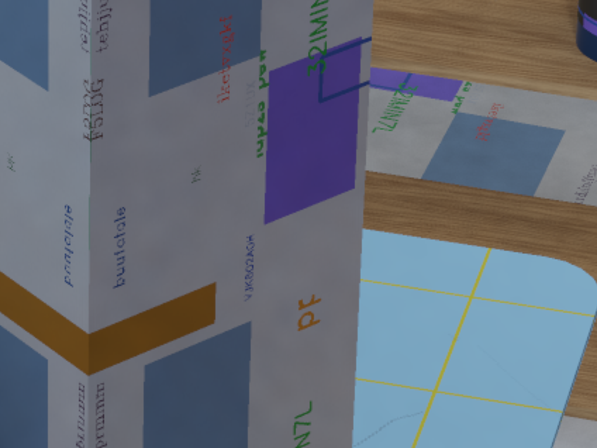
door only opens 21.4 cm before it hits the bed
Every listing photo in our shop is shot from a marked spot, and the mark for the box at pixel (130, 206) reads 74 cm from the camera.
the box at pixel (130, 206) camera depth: 74 cm
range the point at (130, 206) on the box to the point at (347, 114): 5.2 cm
